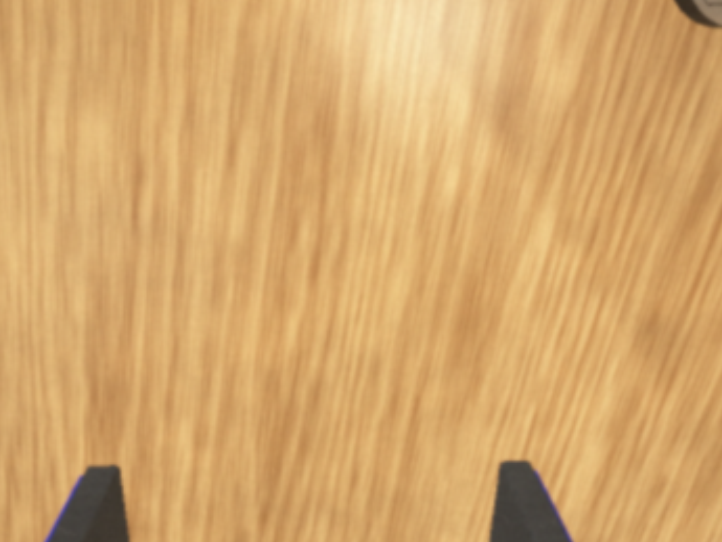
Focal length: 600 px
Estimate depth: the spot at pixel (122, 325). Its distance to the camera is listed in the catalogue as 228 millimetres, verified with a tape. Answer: 228 millimetres
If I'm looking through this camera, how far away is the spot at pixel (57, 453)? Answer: 248 millimetres
